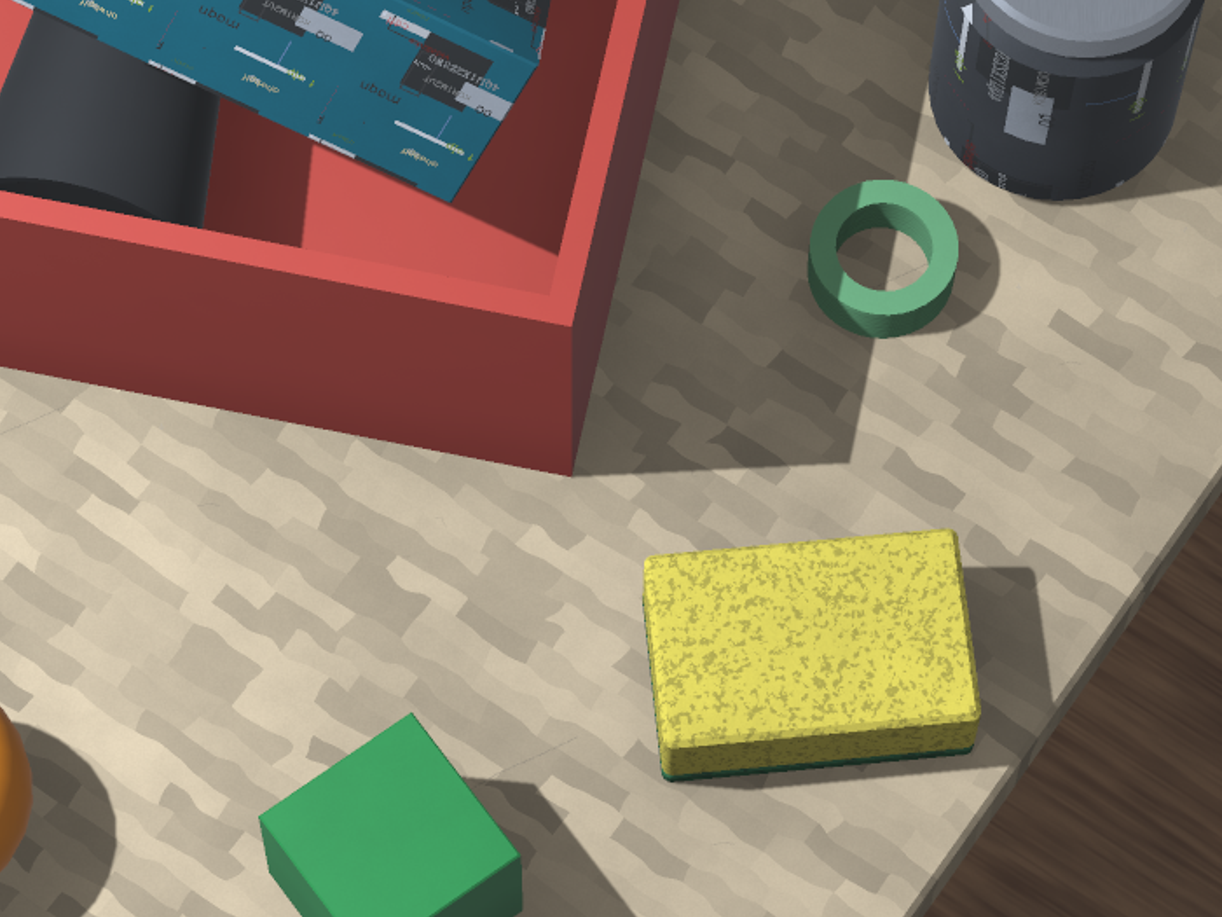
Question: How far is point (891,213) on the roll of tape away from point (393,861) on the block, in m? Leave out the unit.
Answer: 0.29

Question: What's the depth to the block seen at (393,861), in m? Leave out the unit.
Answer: 1.5

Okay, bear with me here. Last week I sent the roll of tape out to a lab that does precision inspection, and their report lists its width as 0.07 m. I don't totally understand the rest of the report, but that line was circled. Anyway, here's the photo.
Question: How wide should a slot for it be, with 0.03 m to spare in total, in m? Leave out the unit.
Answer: 0.1

